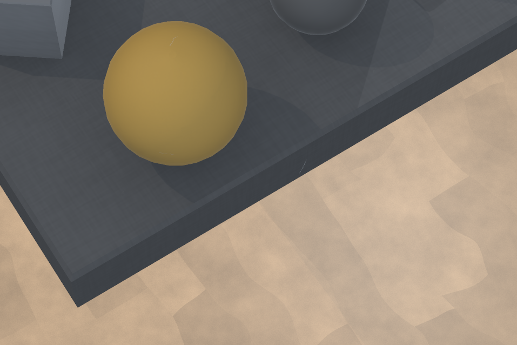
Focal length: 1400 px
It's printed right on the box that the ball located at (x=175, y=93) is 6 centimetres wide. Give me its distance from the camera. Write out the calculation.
Actual span ≈ 6.0 cm (from the question)
Opposite edges: (103, 93), (247, 93)
Apparent span = 247 - 103 = 144 px
Depth = focal length · actual span / apparent span = 1400 · 6.0 / 144 = 58.3 cm
